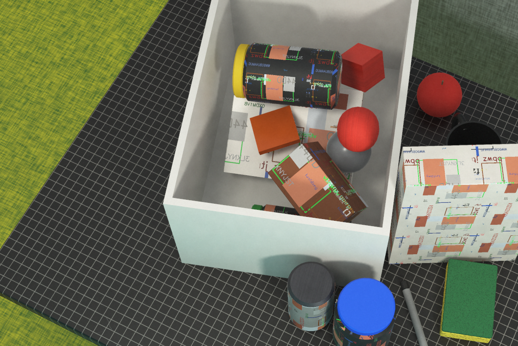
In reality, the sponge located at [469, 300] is 8 cm wide.
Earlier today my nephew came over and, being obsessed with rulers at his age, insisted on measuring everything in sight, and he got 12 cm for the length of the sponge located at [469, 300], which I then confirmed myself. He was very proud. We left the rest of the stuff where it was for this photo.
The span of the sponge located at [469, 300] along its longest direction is 12 cm.
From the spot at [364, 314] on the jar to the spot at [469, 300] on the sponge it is 21 cm.
